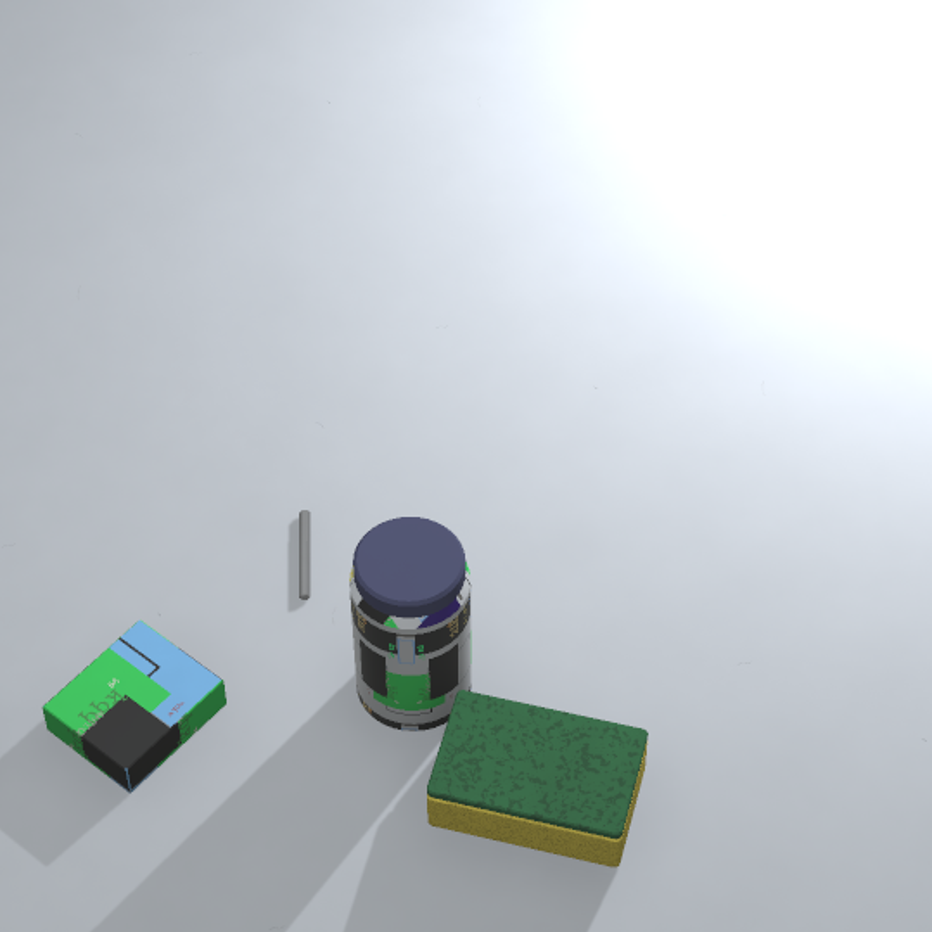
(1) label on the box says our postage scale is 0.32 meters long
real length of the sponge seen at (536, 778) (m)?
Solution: Around 0.11 meters, longest side.
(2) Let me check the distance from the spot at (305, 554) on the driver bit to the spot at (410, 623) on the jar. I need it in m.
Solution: roughly 0.18 meters
